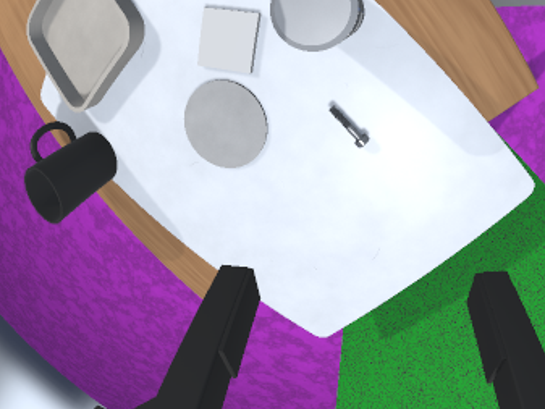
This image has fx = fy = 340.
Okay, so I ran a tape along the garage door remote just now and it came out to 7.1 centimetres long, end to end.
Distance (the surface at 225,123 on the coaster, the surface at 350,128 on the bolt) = 13.6 centimetres.
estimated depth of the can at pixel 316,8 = 17.2 centimetres.
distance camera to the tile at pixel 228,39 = 31.7 centimetres.
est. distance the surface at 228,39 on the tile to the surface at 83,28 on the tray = 21.6 centimetres.
